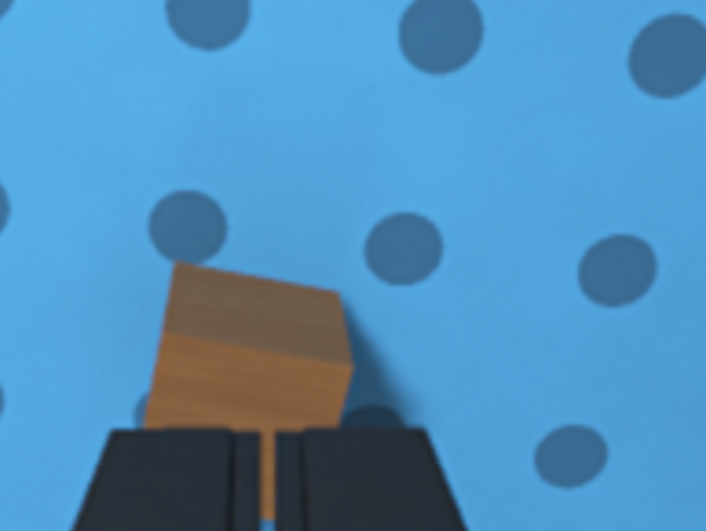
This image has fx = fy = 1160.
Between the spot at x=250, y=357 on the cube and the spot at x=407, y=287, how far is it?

Around 1.9 inches

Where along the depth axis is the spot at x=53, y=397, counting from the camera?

Around 9.9 inches

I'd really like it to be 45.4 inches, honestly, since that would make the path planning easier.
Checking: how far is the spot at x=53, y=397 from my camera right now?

Around 9.9 inches

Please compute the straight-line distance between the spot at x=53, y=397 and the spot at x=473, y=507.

Around 3.9 inches

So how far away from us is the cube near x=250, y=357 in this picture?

Around 8.4 inches

